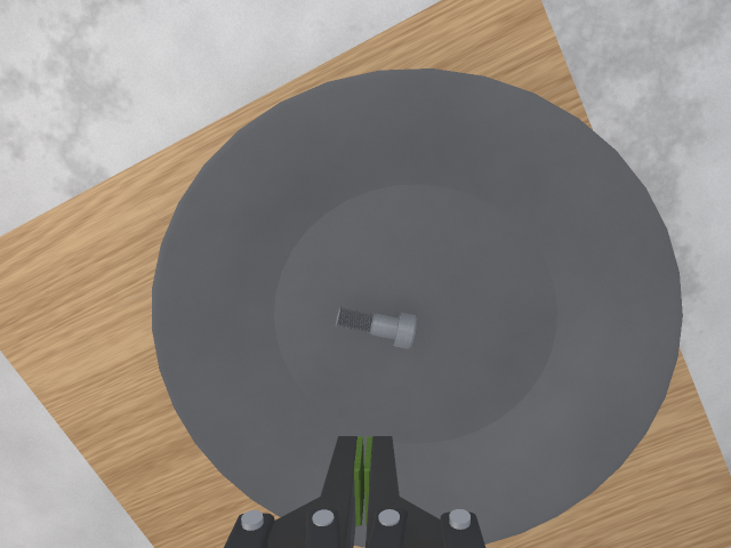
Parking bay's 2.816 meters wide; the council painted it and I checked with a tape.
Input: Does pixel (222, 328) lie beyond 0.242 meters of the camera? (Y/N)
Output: Y
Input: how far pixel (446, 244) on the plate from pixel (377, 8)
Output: 0.101 meters
